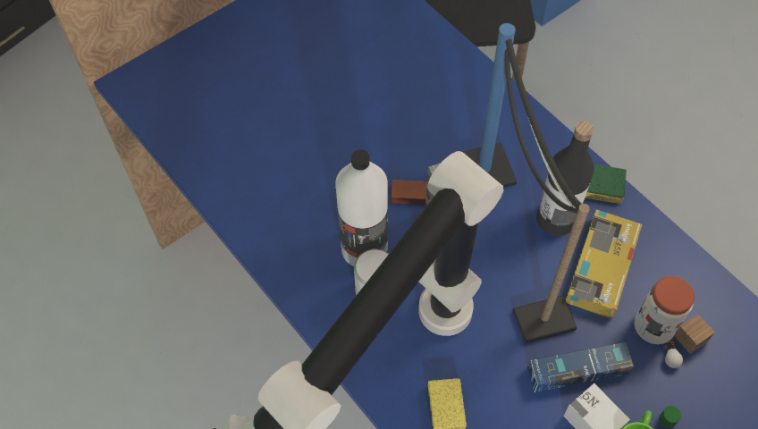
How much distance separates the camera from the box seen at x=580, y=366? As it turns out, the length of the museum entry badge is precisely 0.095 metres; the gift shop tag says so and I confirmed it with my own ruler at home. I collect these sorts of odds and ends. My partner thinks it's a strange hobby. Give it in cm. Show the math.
True size ≈ 17.9 cm
Edge pixels: (530, 376), (631, 357)
Size in pixels = √((631 − 530)² + (376 − 357)²) = 103 px
Focal length ≈ 930 px
Distance = focal length × true size / size in pixels = 930 × 17.9 / 103 = 161.6 cm
